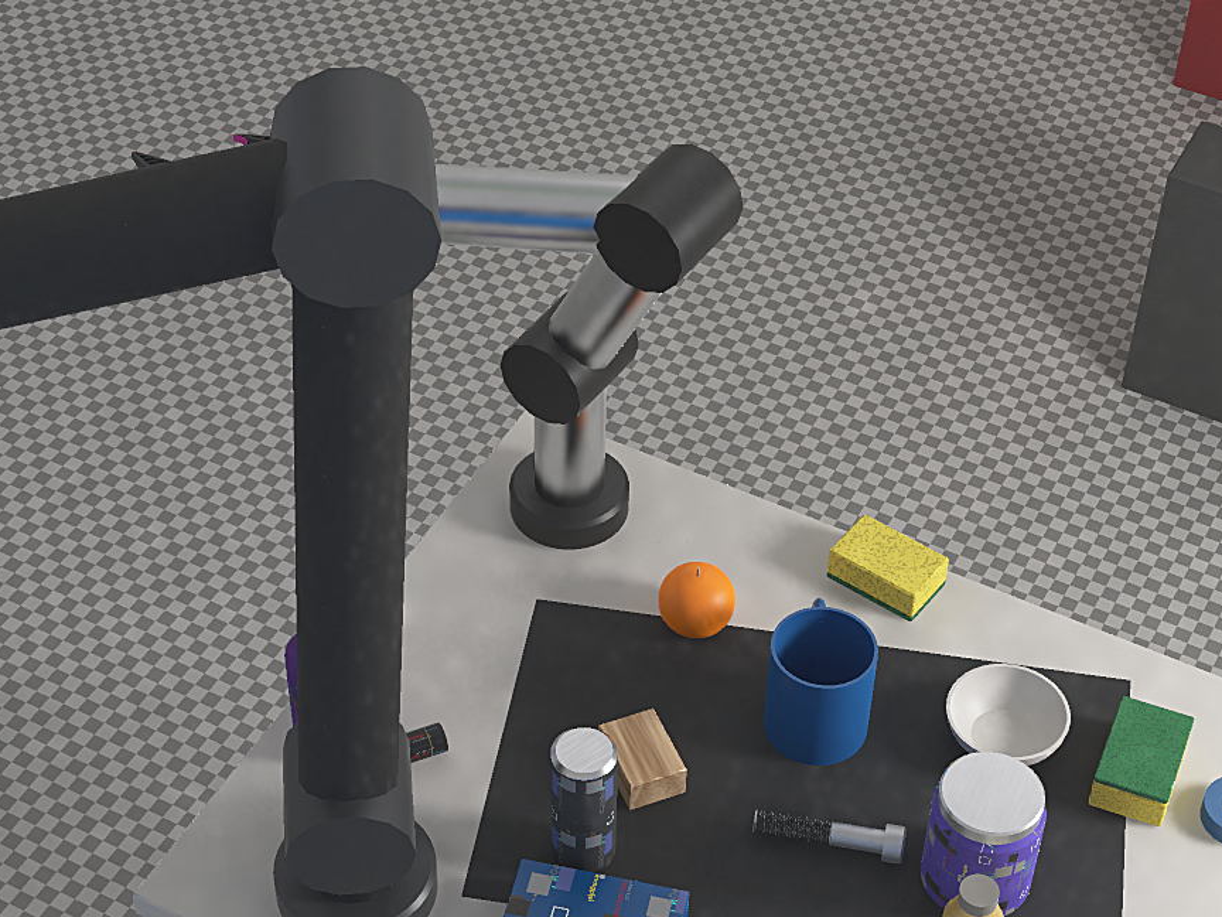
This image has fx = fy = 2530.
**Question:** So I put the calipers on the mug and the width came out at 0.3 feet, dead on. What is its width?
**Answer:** 0.3 feet

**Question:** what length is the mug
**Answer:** 0.5 feet

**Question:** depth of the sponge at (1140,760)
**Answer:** 7.4 feet

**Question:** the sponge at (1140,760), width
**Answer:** 0.2 feet

